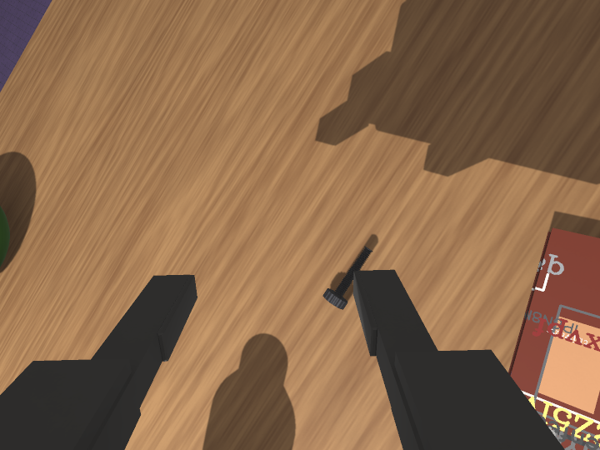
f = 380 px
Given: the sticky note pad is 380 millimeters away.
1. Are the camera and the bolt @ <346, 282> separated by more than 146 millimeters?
Yes
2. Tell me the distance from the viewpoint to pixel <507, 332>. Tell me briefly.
Pixel <507, 332> sits 189 millimeters from the camera.
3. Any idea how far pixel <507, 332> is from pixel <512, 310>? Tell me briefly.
Measured in 3D, the distance from pixel <507, 332> to pixel <512, 310> is 11 millimeters.
